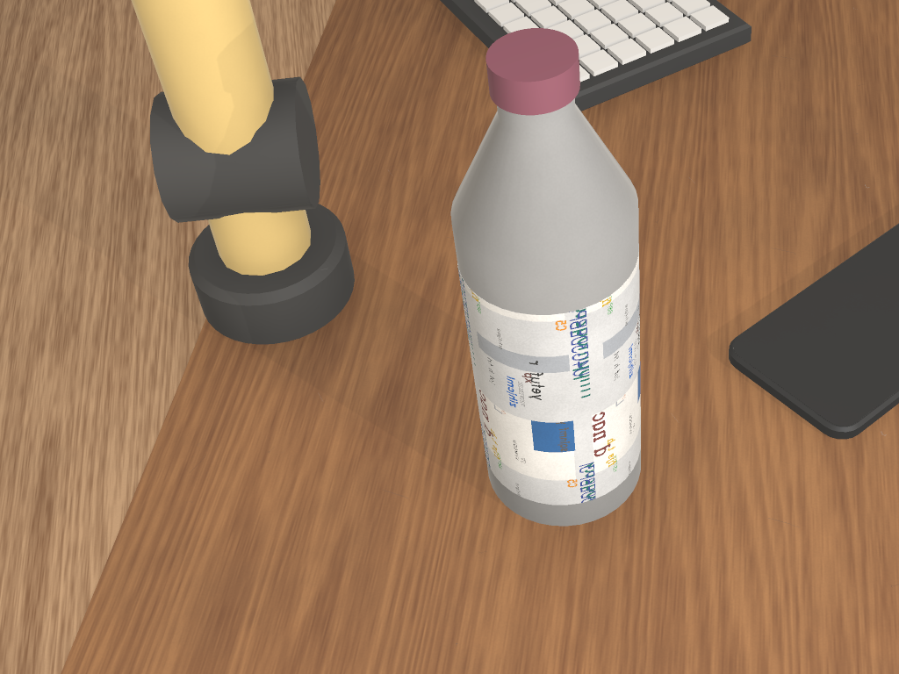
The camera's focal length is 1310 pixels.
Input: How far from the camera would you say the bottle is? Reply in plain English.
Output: The range from the camera to the bottle is 0.454 m.
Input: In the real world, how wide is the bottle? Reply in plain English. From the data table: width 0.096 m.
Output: The width of the bottle is 0.096 m.
